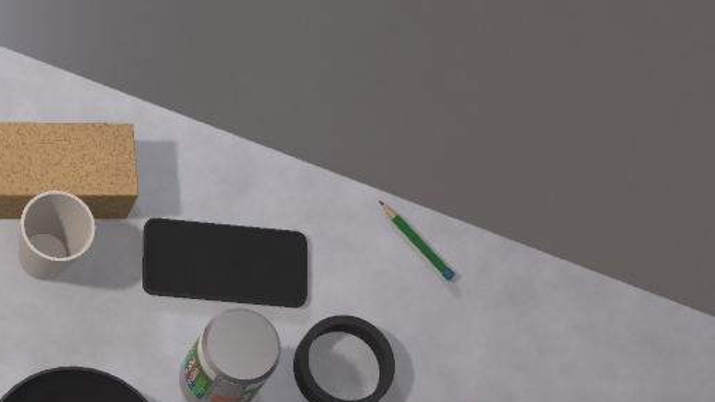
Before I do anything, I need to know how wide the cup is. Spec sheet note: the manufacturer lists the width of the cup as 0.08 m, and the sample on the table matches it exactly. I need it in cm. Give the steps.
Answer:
True size ≈ 8.0 cm (from the question)
So the width is 8.0 cm.
